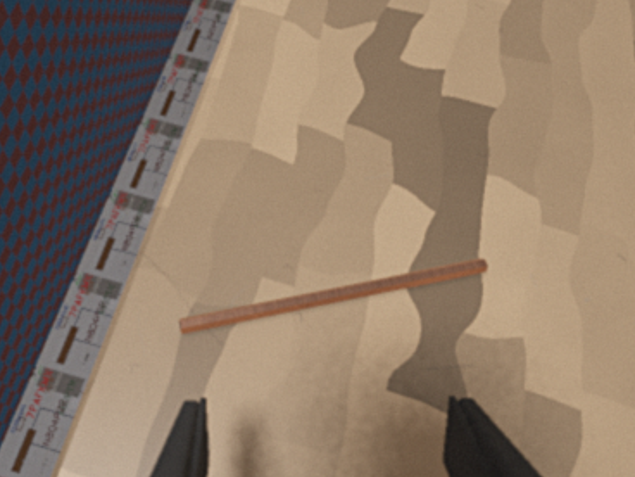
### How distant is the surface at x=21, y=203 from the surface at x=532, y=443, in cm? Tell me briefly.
roughly 78.1 cm

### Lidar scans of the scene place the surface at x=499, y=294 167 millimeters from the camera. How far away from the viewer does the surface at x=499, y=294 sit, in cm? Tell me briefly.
Depth: 16.7 cm.

